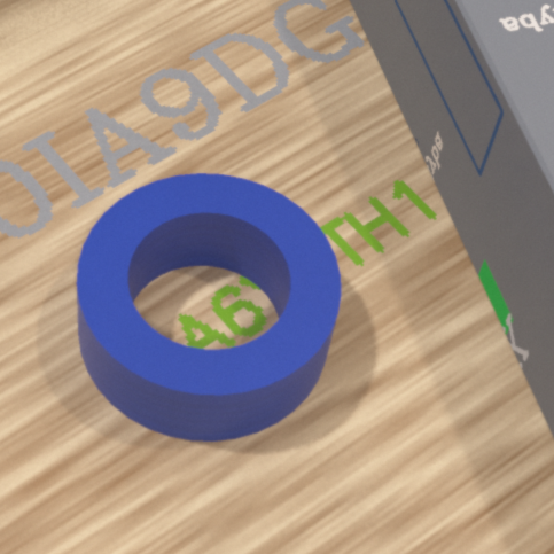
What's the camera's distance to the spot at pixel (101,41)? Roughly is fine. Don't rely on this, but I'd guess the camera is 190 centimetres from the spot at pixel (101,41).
34 centimetres
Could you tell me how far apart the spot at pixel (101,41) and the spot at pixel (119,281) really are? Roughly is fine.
8 centimetres
